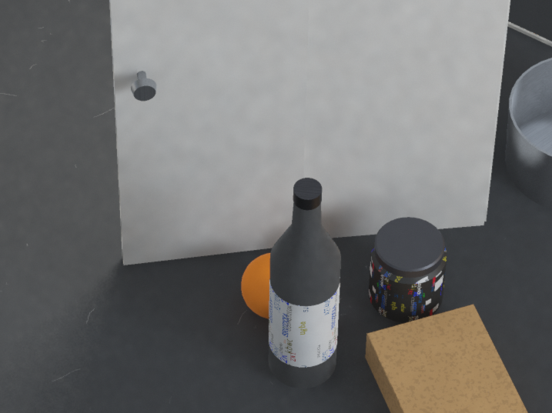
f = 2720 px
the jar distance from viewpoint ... 3.01m.
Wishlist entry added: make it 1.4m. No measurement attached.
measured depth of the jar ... 3.01m.
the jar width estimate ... 0.08m.
